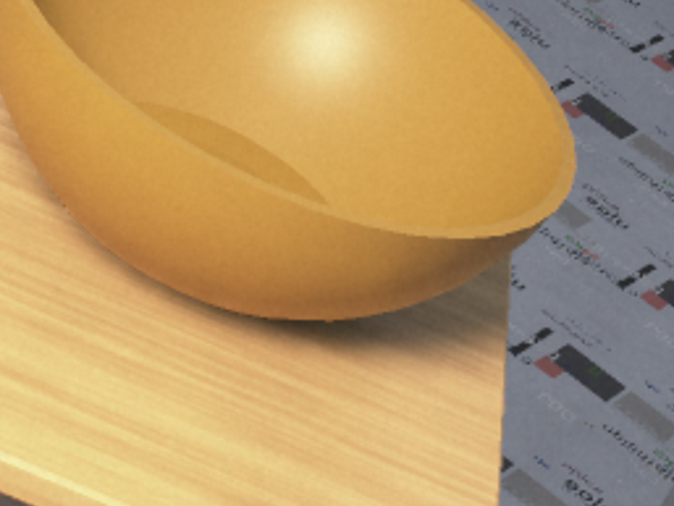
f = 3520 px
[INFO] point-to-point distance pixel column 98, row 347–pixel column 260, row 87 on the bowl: 9.9 centimeters
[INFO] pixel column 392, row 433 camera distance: 65.9 centimeters
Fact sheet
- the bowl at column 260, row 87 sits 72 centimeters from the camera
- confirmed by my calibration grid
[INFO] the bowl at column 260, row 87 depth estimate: 72 centimeters
